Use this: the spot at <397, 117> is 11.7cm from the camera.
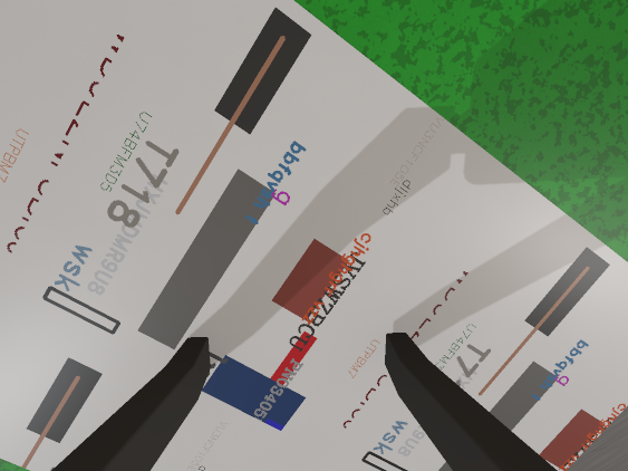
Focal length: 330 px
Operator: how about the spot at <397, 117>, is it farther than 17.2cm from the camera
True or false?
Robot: False
